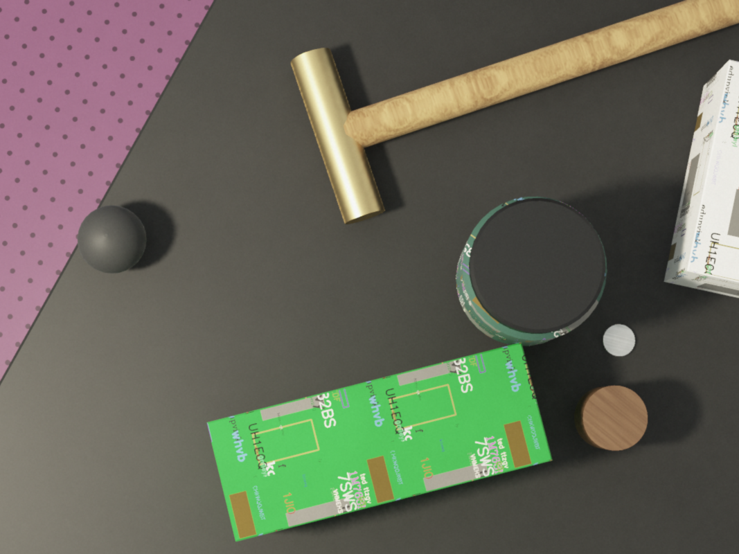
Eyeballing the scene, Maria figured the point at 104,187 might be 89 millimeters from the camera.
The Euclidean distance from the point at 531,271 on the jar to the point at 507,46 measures 189 millimeters.
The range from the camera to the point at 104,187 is 1917 millimeters.
